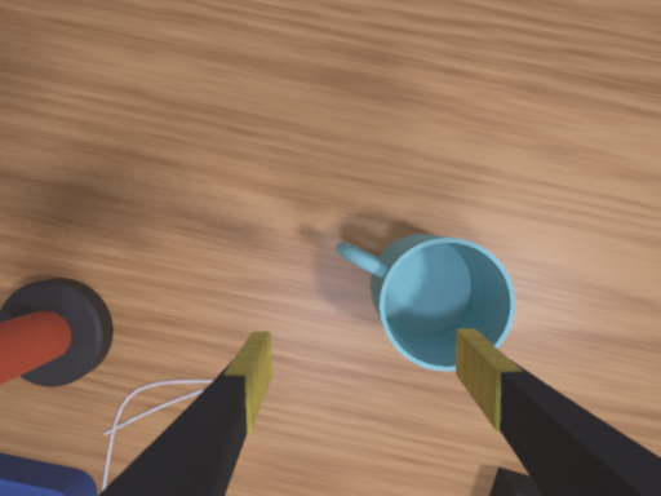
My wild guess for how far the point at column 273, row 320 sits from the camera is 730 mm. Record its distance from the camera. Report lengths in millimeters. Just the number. 350
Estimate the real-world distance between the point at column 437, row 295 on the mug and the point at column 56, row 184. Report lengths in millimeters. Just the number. 338
